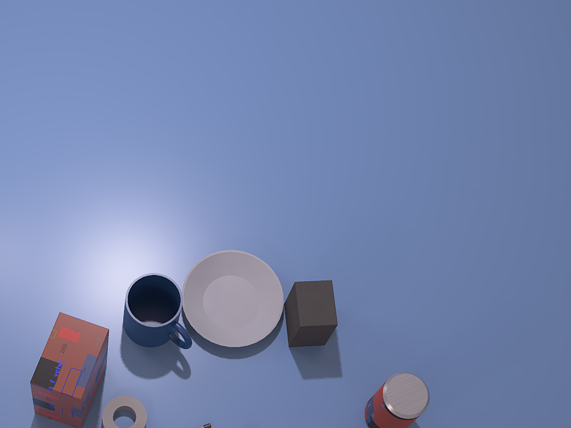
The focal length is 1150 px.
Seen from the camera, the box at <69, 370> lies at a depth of 1.46m.
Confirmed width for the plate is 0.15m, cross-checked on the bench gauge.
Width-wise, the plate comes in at 0.15m.
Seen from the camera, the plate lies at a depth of 1.73m.
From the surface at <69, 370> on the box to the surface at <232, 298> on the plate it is 0.33m.
